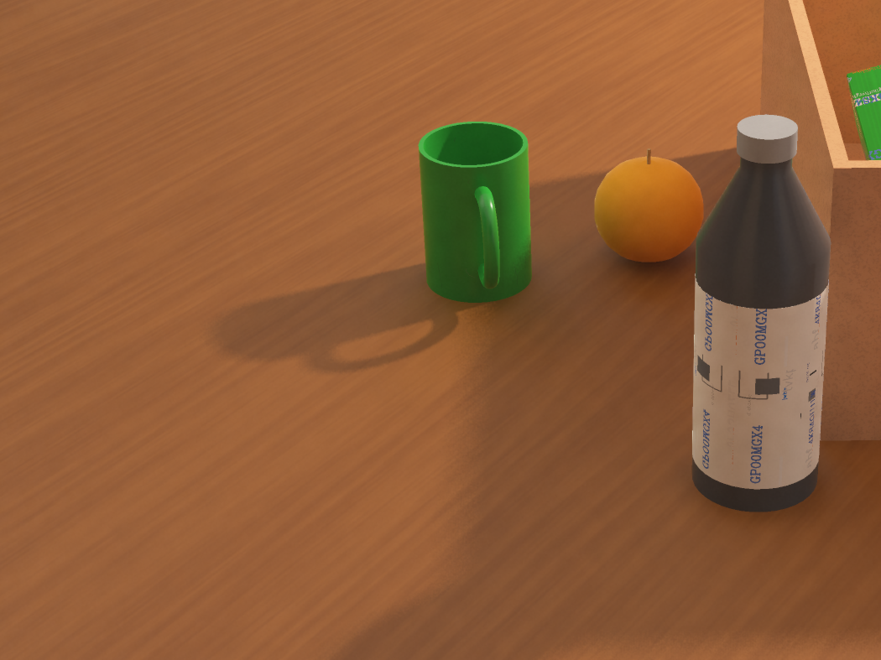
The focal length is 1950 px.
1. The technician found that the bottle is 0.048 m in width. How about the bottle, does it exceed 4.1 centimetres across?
yep
